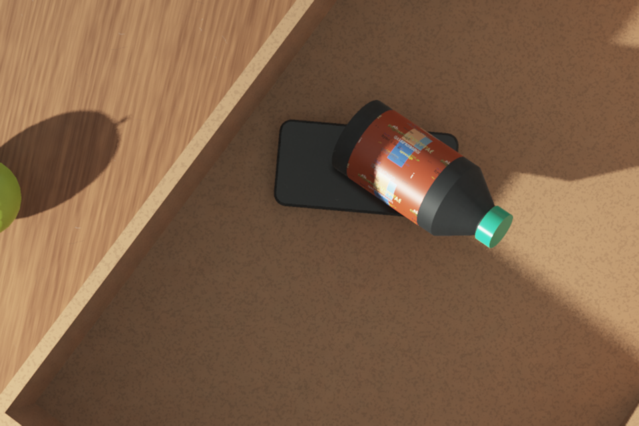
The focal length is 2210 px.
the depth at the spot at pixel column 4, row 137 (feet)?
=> 5.8 feet.
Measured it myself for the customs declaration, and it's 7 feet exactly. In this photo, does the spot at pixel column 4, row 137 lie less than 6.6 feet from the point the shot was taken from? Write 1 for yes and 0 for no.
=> 0
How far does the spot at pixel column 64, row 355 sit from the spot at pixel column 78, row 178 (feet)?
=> 0.6 feet
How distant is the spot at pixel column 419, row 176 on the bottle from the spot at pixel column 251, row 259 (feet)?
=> I get 0.7 feet.
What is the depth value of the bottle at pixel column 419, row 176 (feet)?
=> 6.6 feet.
